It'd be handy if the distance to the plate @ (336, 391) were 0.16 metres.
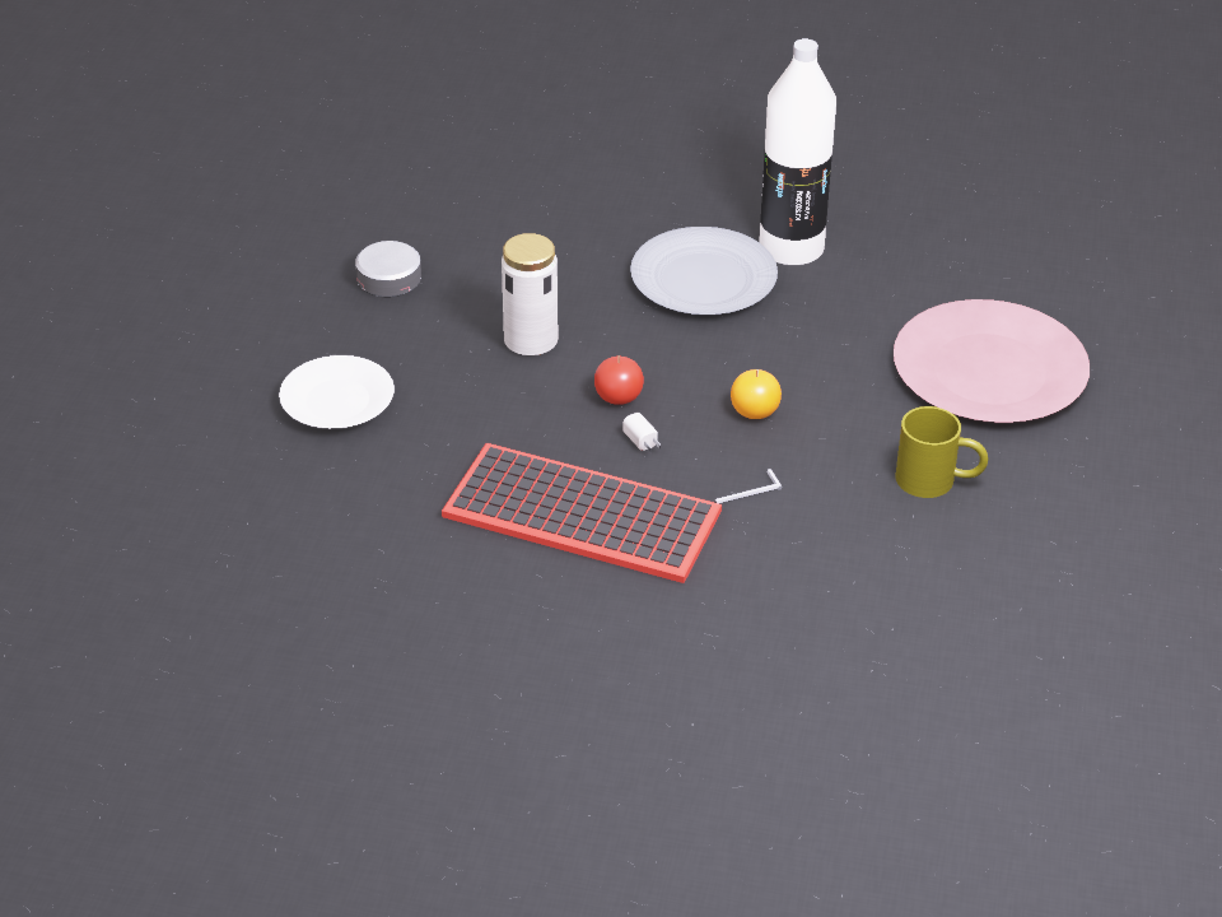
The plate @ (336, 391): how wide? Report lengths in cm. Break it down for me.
Depth ≈ 282.4 cm
Opposite edges: (280, 391), (392, 391)
Size in pixels = 392 - 280 = 112 px
Focal length ≈ 2280 px
Real size = depth × size in pixels / focal length = 282.4 × 112 / 2280 = 13.9 cm
